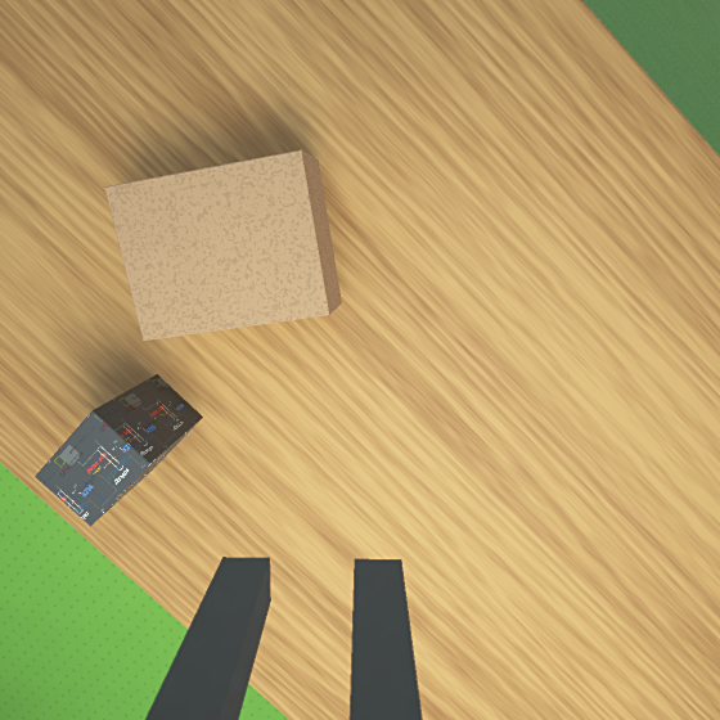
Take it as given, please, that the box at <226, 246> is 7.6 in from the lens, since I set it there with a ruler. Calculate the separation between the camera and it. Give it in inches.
7.6 in.

